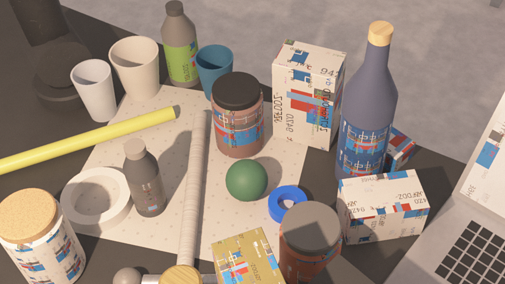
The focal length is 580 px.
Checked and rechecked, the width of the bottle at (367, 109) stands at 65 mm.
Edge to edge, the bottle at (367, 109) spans 65 mm.
